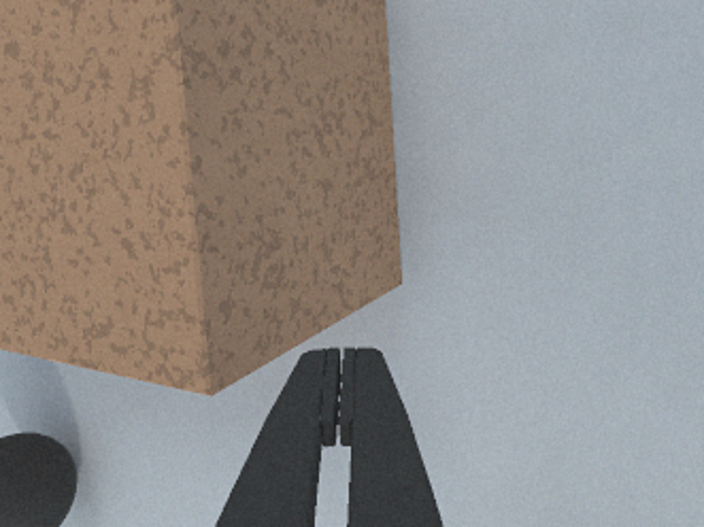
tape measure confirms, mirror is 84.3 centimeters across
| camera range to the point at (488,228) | 19.3 centimeters. |
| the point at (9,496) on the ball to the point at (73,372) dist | 5.9 centimeters. |
